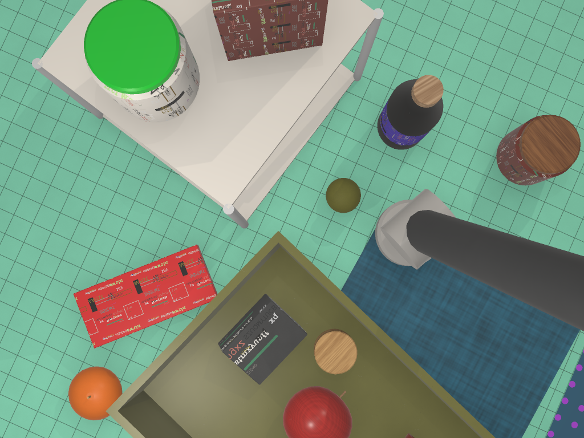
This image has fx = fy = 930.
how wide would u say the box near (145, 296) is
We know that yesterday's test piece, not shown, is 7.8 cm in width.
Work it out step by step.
Distance ≈ 112.0 cm
Edges: (135, 268), (156, 322)
Apparent size = sqrt((156 - 135)^2 + (322 - 268)^2) = 58 px
Real size = distance * apparent size / focal length = 112.0 * 58 / 930 = 7.0 cm
